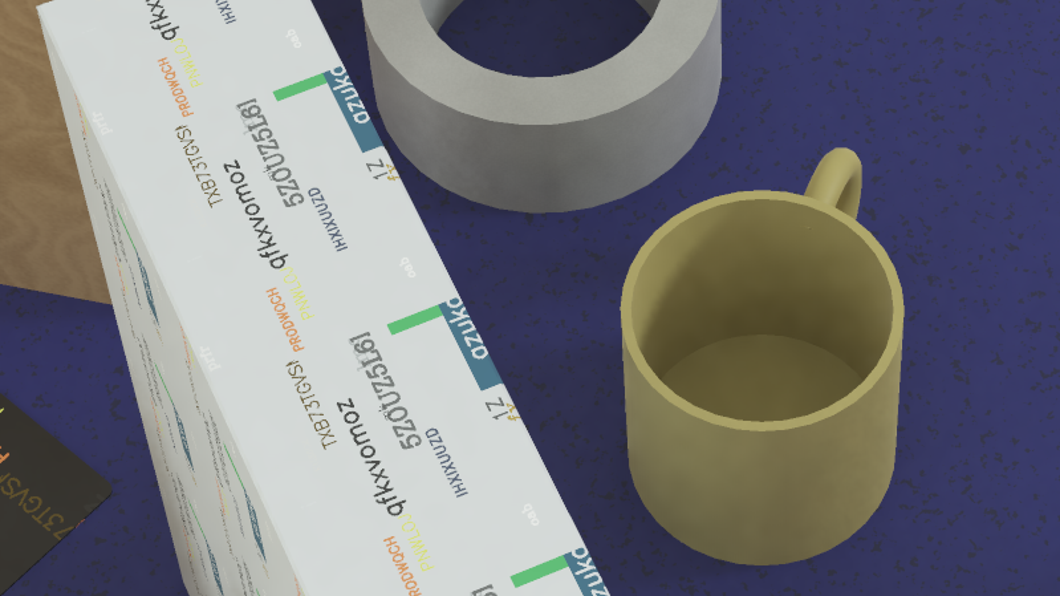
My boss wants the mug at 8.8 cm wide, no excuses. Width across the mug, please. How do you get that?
Distance ≈ 111.3 cm
Edge pixels: (624, 365), (901, 351)
Span in pixels = √((901 − 624)² + (365 − 351)²) = 277 px
Focal length ≈ 3980 px
True span = distance × span in pixels / focal length = 111.3 × 277 / 3980 = 7.7 cm
